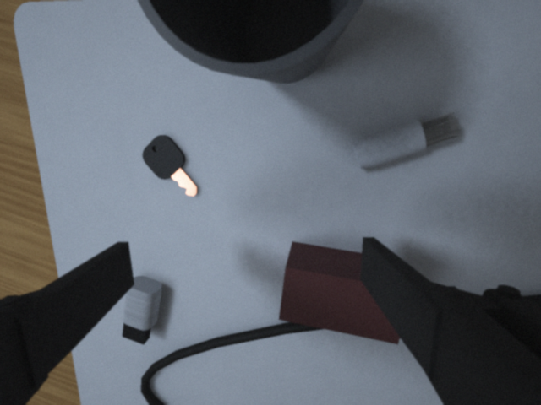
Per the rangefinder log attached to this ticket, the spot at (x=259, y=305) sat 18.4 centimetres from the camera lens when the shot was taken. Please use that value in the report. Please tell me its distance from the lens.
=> 18.4 centimetres
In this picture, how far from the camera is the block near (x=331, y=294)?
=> 13.5 centimetres
